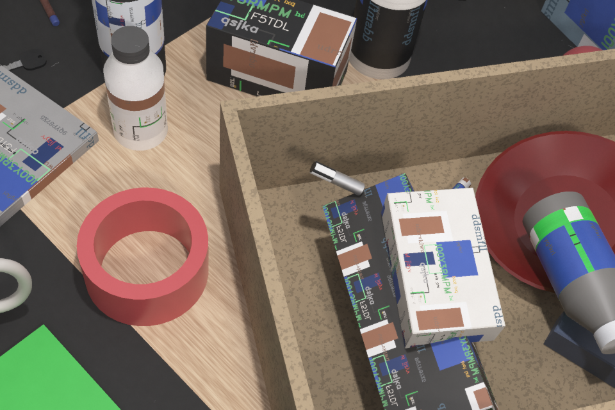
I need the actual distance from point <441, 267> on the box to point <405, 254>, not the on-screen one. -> 1 inch
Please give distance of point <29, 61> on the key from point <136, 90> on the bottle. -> 6.8 inches
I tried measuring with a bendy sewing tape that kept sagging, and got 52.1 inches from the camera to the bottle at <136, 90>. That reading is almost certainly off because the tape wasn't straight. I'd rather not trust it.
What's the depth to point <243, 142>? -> 25 inches
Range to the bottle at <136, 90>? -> 27.6 inches
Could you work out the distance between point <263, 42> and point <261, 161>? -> 4.5 inches
